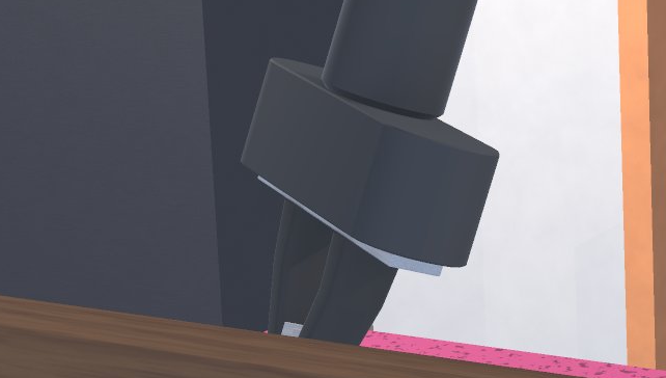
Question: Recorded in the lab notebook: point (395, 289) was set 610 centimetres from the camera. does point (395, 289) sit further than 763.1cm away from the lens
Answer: No.

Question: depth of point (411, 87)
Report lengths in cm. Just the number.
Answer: 140.5

